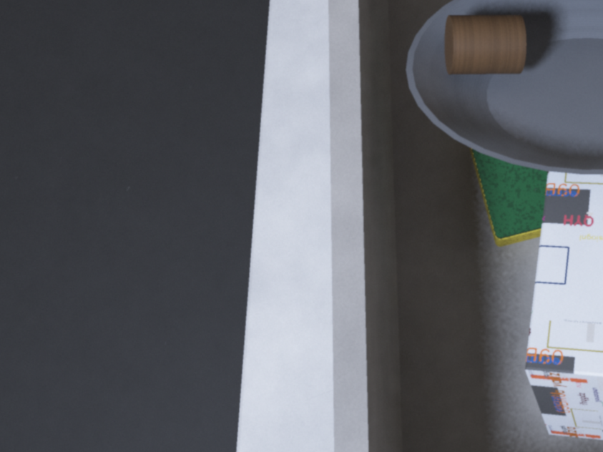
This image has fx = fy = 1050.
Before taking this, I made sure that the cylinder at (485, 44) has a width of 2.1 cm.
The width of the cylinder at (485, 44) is 2.1 cm.
